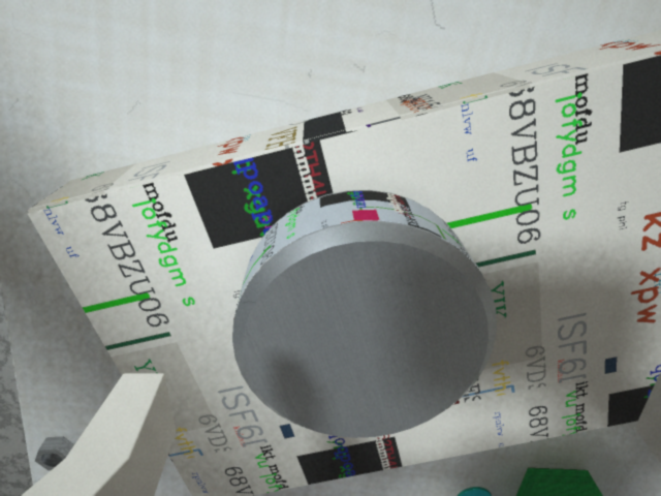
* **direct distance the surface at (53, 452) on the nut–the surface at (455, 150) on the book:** 25.2 centimeters
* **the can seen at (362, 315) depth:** 14 centimeters
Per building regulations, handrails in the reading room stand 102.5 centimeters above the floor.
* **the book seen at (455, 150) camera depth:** 15.4 centimeters
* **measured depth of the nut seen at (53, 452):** 24.5 centimeters
